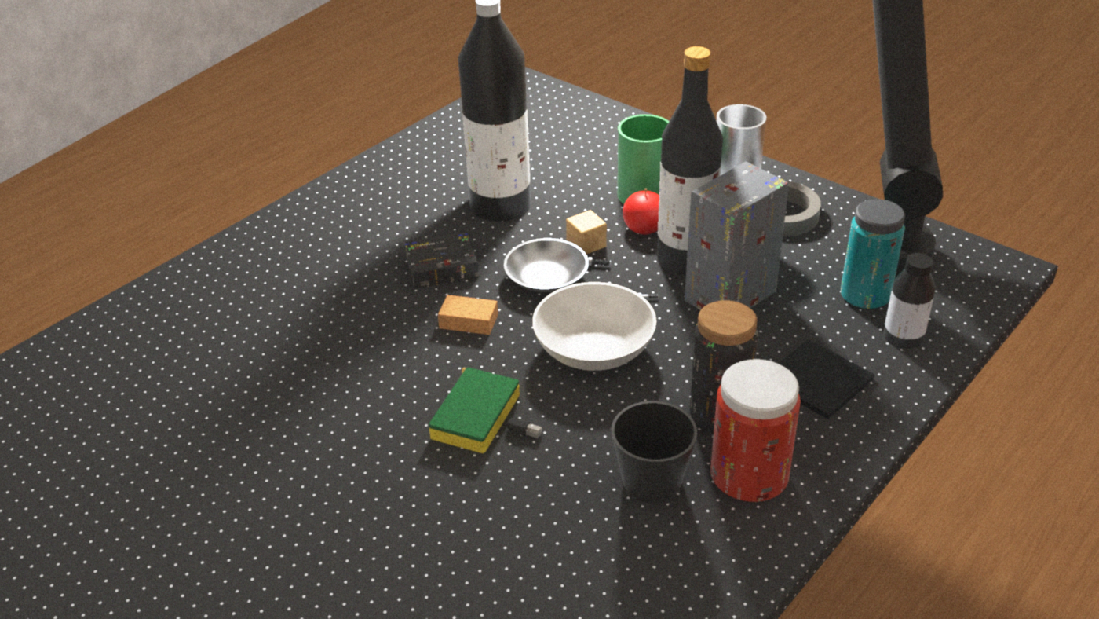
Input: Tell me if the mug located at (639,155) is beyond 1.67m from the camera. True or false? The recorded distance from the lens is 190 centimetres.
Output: True
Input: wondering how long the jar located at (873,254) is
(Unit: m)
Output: 0.16
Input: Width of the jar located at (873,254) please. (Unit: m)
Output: 0.07
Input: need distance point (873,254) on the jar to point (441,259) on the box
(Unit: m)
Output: 0.65
